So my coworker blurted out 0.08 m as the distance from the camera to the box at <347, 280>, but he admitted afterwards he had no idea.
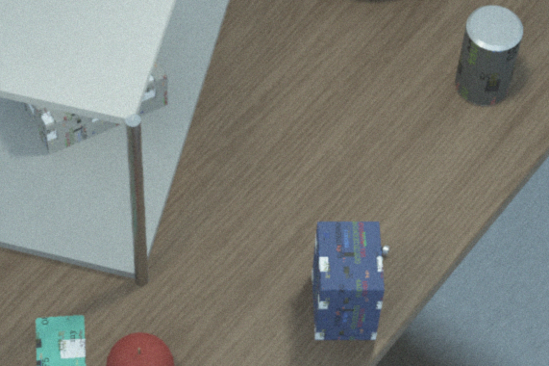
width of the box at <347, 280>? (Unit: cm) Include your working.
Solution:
Distance: about 187.1 cm
Endpoints: (312, 280), (383, 280)
Size in pixels = 383 - 312 = 71 px
Focal length: about 1760 px
Real size = distance * size in pixels / focal length = 187.1 * 71 / 1760 = 7.5 cm
